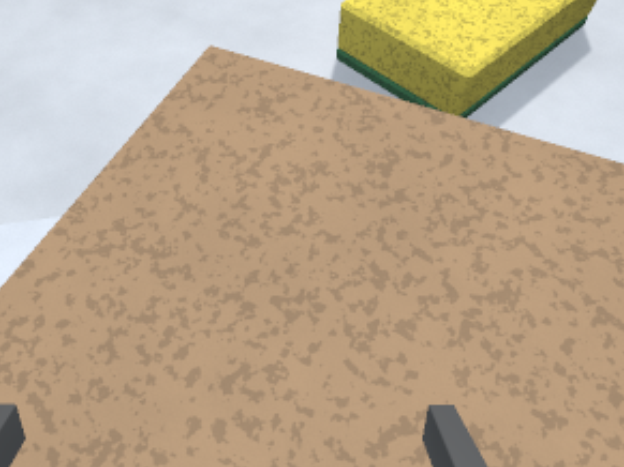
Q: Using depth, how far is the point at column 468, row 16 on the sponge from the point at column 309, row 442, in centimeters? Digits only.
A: 20.2
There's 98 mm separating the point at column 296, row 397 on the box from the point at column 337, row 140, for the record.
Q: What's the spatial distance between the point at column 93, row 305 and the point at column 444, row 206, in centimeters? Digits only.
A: 11.7
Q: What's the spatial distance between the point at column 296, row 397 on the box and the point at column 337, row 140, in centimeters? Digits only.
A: 9.8
